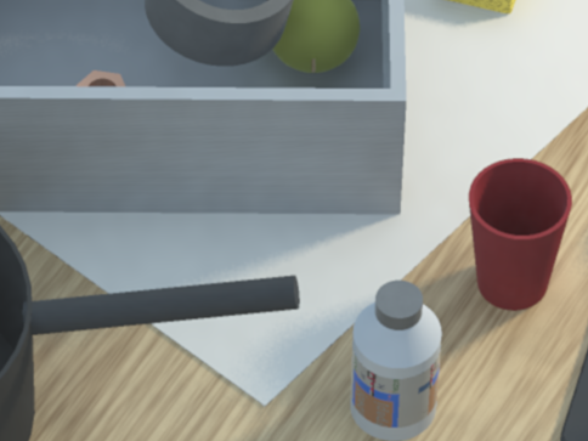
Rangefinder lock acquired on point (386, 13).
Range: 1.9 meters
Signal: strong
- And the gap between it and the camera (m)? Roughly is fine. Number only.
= 1.9
